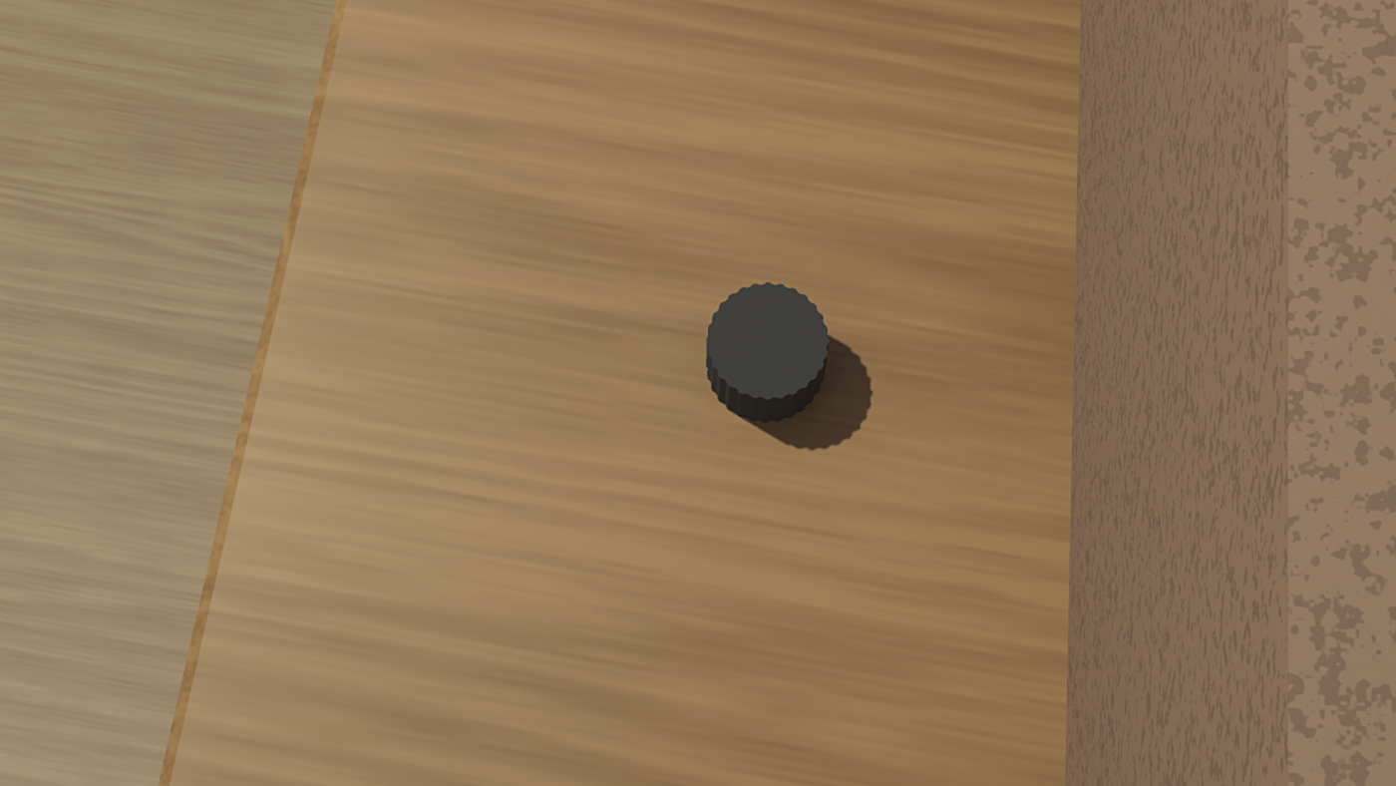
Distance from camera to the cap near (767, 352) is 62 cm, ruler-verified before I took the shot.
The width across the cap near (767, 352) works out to 2 cm.
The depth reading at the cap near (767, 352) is 62 cm.
